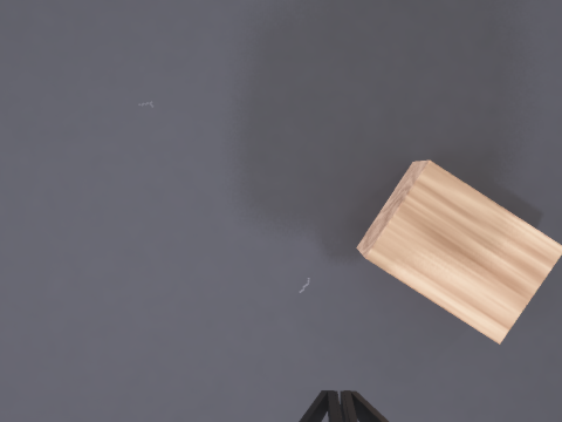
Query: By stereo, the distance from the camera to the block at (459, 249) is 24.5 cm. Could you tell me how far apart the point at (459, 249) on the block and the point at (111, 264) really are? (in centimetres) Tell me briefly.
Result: Straight line: 17.2 cm.
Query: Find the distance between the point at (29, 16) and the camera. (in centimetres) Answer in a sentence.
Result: The camera is 27.7 cm from the point at (29, 16).
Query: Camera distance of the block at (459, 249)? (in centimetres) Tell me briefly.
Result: According to the information above, 24.5 cm.
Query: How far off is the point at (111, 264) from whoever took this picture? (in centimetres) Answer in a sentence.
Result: The depth is 28.5 cm.
